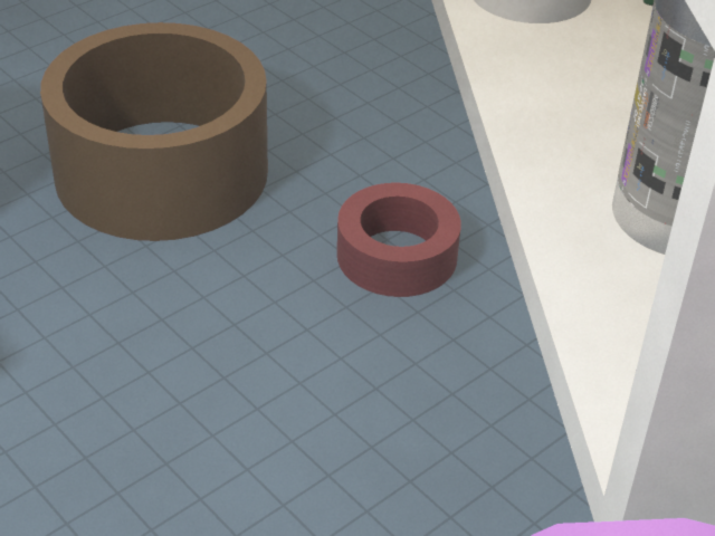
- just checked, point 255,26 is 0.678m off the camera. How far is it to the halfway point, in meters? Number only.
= 0.339
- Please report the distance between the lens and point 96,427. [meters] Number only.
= 0.472
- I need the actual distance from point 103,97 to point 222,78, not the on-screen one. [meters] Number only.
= 0.055
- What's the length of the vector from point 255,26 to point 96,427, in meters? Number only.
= 0.279
